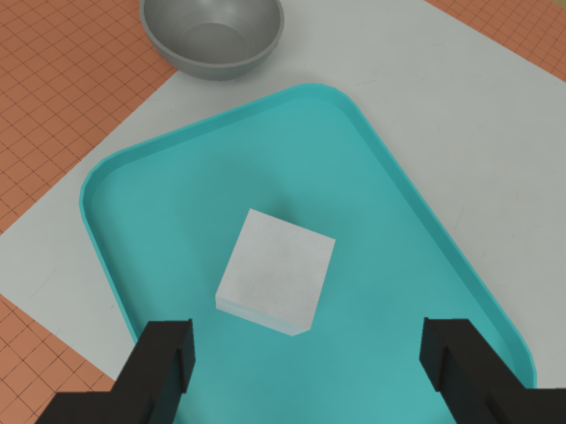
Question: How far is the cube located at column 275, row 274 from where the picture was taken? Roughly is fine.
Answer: 0.2 metres

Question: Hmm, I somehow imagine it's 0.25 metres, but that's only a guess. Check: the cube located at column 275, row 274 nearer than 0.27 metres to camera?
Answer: yes

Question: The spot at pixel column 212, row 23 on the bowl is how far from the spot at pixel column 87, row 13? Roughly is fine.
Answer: 0.1 metres

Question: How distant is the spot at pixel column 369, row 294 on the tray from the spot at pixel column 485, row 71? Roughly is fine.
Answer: 0.24 metres

